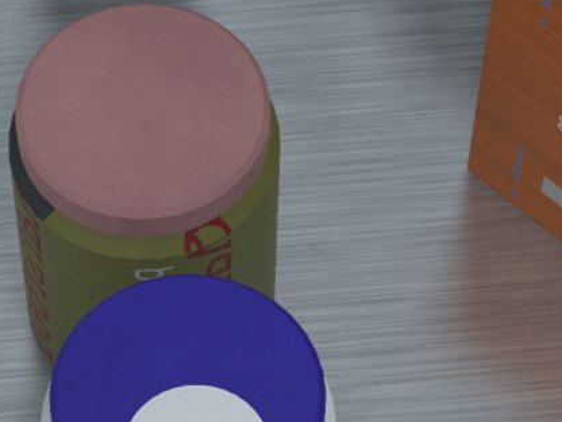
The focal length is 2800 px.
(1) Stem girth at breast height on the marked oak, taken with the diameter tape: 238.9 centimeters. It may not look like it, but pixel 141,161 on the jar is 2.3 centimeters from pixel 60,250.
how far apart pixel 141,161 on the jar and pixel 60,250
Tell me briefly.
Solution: 2.3 centimeters
